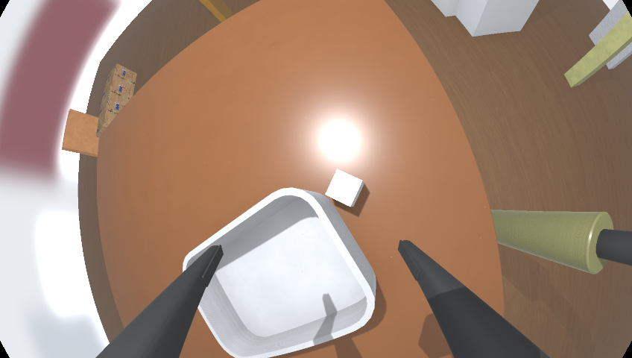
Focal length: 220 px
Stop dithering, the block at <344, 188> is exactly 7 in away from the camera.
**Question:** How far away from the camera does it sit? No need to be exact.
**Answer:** 7 in

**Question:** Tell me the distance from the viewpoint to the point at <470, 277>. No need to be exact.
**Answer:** About 6 in

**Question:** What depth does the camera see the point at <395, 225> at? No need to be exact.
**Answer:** About 7 in

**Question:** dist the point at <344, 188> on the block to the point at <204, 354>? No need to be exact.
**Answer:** About 13 in

